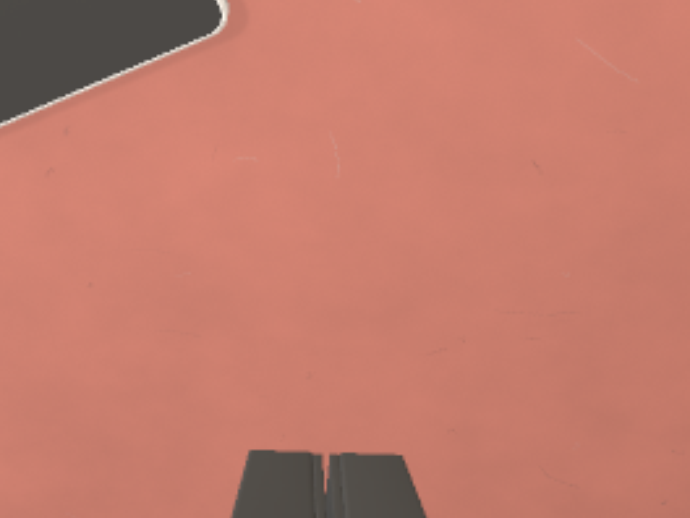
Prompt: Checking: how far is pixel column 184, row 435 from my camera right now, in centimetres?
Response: 53.8 centimetres

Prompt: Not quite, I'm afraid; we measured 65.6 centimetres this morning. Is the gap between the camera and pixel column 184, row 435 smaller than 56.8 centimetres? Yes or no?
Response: no

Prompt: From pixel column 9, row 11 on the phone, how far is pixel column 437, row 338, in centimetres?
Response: 27.3 centimetres

